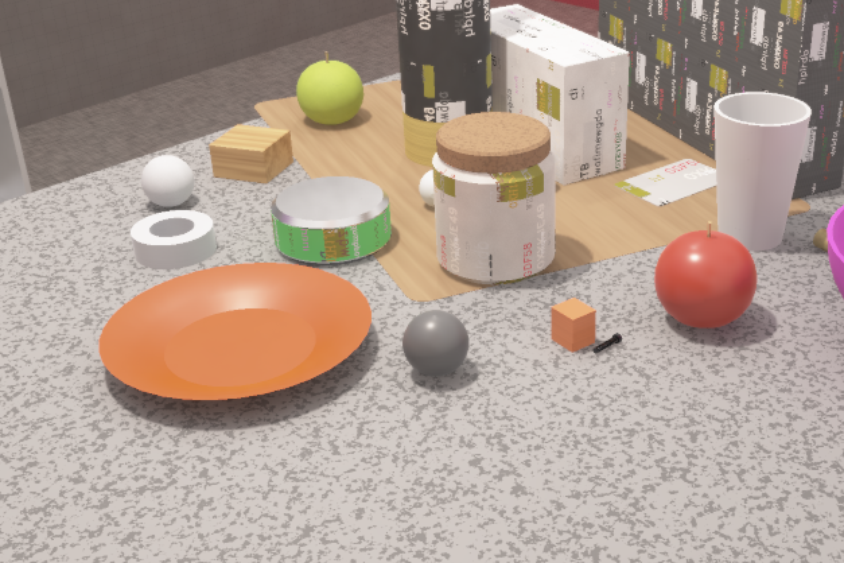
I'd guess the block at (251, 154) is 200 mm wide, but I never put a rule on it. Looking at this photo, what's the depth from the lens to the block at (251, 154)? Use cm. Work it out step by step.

Actual span ≈ 6.8 cm
Edge pixels: (210, 149), (293, 158)
Span in pixels = √((293 - 210)² + (158 - 149)²) = 83 px
Focal length ≈ 1180 px
Depth = focal length × actual span / span in pixels = 1180 × 6.8 / 83 = 96.7 cm
